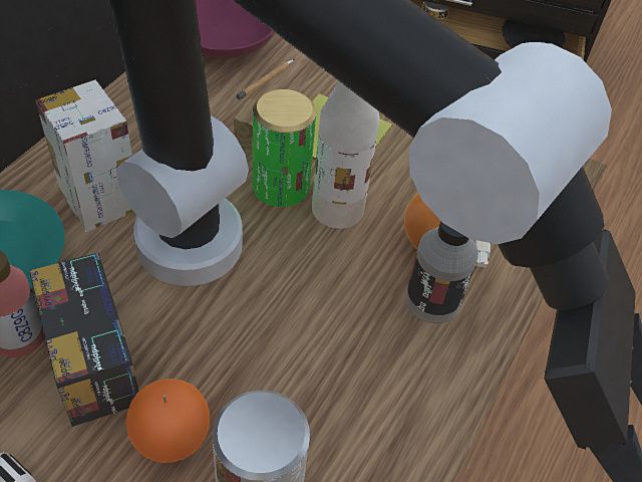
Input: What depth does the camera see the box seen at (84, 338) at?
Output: 66.7 cm
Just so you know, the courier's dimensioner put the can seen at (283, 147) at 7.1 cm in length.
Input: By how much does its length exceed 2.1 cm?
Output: 5 cm
